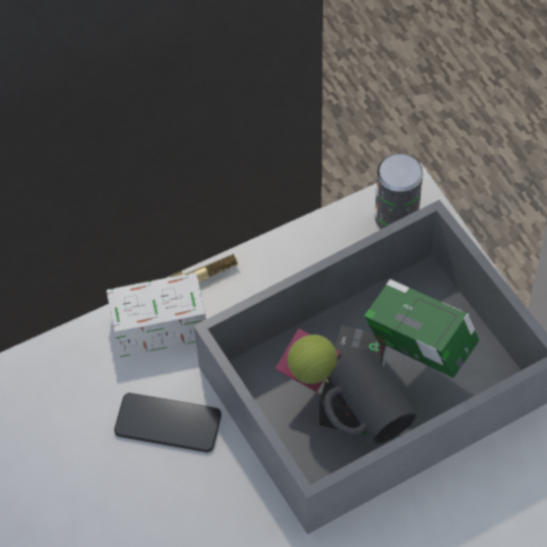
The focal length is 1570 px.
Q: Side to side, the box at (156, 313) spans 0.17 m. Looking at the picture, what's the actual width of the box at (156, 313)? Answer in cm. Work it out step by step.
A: True size ≈ 17.0 cm (given)
No estimate is needed, so the answer is 17.0 cm.
